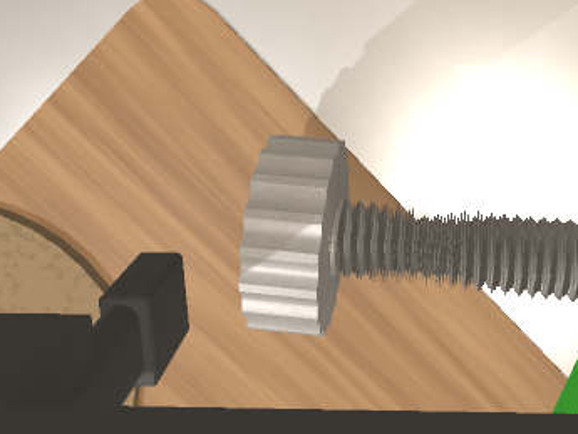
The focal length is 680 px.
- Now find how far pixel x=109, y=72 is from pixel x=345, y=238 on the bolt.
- Roughly 8.3 centimetres in a straight line.
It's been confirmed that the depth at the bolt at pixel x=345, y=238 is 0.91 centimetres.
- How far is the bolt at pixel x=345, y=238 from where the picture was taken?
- That 0.91 centimetres doesn't fit this picture. I'd estimate 16.2 centimetres.
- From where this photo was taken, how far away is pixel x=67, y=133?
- Close to 20.3 centimetres.
